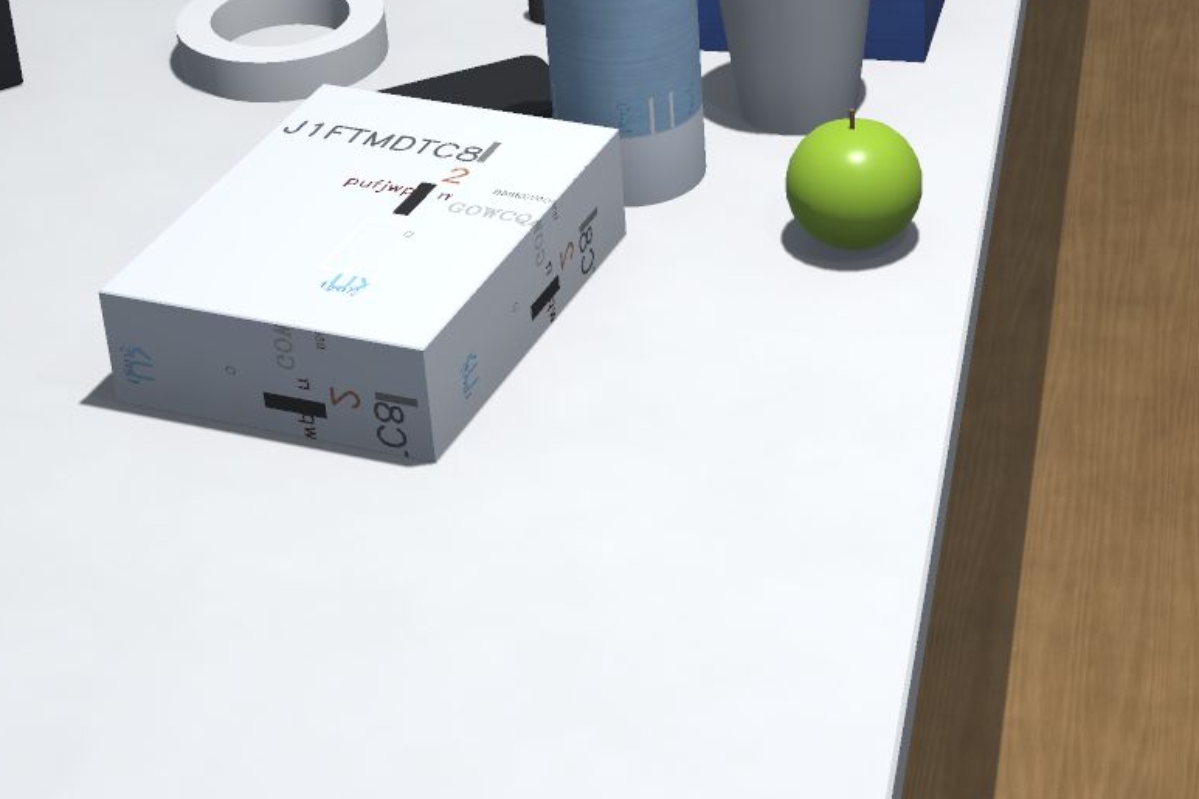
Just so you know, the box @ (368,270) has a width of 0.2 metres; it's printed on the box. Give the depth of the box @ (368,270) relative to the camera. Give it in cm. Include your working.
Physical size = 20.0 cm (given)
Edge pixels: (156, 238), (567, 302)
Apparent size = sqrt((567 - 156)^2 + (302 - 238)^2) = 416 px
Focal length: about 3150 px
Distance from the camera = focal length * physical size / apparent size = 3150 * 20.0 / 416 = 151.4 cm
